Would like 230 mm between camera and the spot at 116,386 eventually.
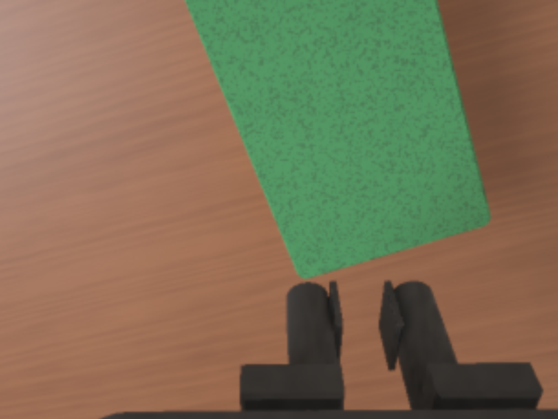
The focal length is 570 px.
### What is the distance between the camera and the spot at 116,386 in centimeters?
29.3

